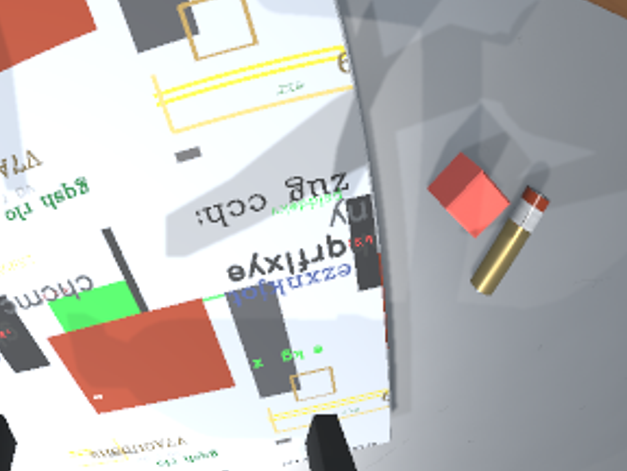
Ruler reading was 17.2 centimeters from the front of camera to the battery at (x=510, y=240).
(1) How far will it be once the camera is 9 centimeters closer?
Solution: Going by the figure you gave, it's 8.2 centimeters.
